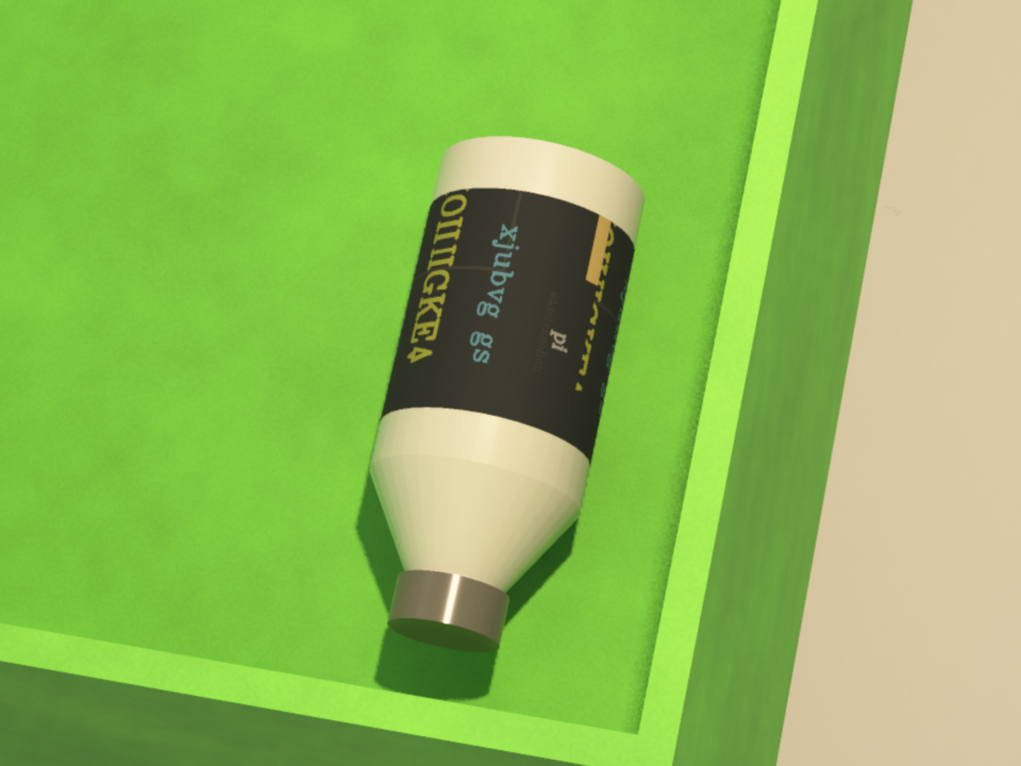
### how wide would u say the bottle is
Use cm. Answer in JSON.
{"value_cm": 5.6}

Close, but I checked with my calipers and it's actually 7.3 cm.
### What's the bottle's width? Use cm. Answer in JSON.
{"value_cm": 7.3}

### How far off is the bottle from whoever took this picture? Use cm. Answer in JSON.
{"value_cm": 93.6}

